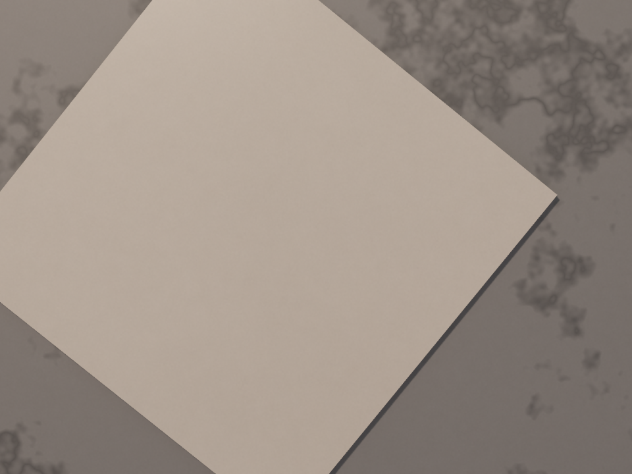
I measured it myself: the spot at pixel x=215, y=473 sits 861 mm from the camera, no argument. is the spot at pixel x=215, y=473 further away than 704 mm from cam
yes
